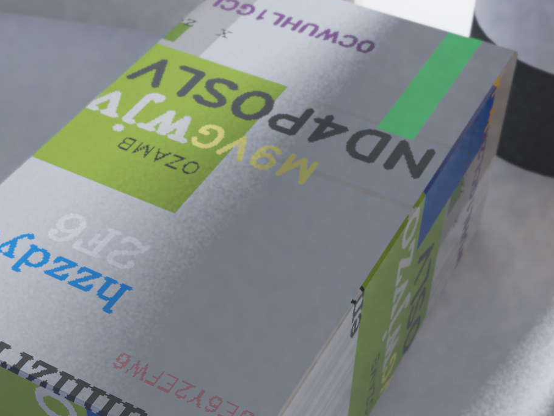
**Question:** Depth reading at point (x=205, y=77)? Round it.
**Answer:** Around 28 cm

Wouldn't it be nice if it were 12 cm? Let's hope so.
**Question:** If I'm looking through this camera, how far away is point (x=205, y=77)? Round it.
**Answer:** Around 28 cm

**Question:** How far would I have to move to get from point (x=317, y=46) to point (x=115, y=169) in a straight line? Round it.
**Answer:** Around 7 cm

